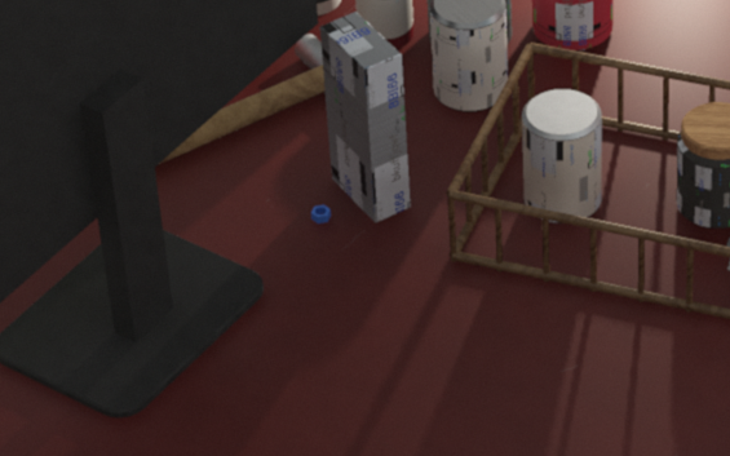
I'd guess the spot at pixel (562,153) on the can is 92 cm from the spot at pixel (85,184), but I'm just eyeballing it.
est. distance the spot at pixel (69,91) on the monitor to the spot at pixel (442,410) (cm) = 44
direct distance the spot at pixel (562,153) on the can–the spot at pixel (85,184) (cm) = 46
